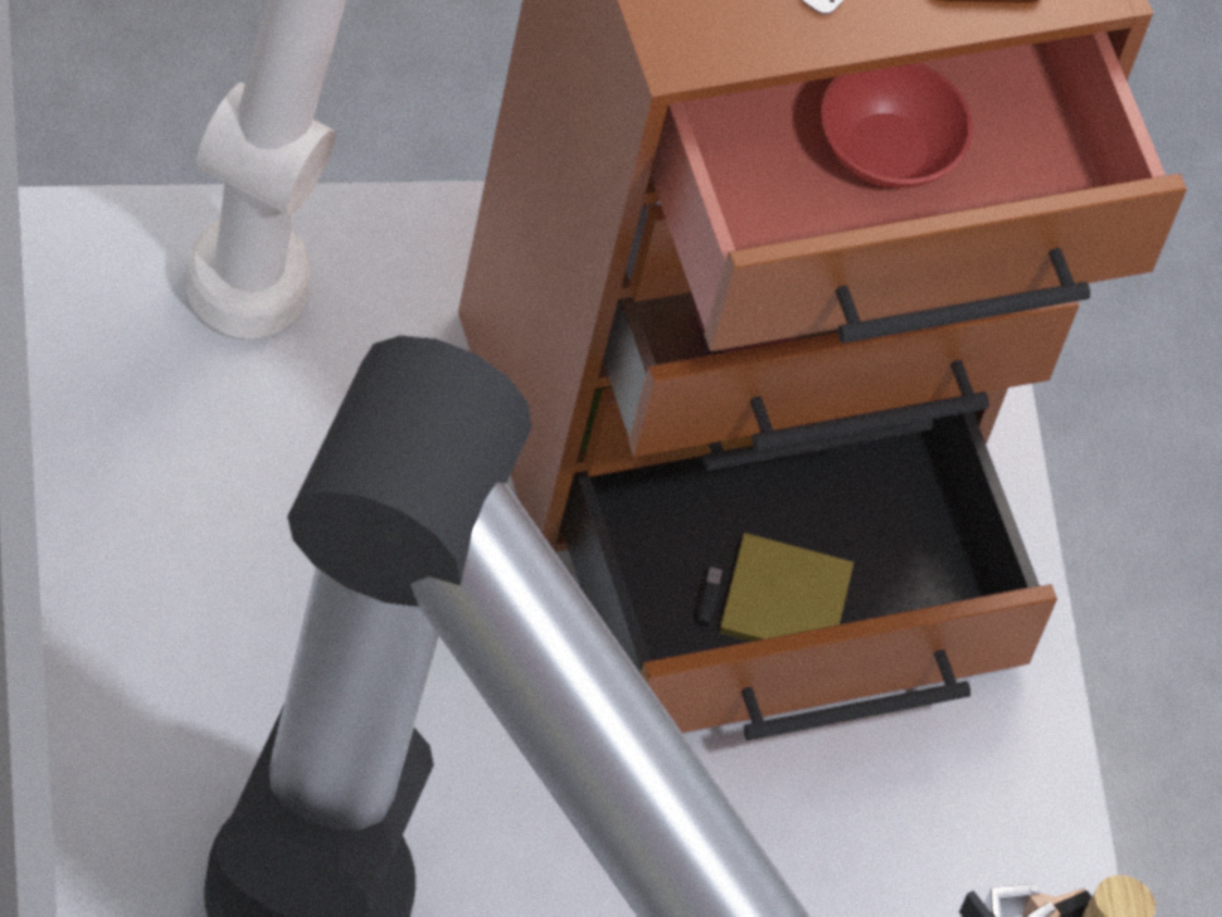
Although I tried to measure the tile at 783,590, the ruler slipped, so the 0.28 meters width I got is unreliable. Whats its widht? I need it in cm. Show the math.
Depth ~ 335.5 cm
Opposite edges: (733, 583), (841, 610)
Span in the image = sqrt((841 - 733)**2 + (610 - 583)**2) = 111 px
Focal length ~ 5020 px
Actual span = depth * span in the image / focal length = 335.5 * 111 / 5020 = 7.4 cm
